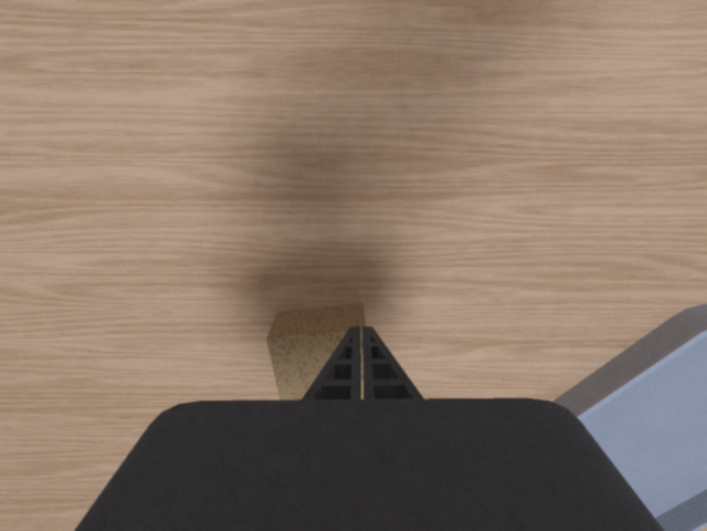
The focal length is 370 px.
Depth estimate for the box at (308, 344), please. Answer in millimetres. 216 millimeters
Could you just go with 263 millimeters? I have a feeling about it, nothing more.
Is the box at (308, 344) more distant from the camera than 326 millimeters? no
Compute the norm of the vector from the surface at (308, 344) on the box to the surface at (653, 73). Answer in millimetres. 234 millimeters
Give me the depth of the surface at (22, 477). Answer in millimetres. 302 millimeters
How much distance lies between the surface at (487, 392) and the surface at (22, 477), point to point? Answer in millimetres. 375 millimeters
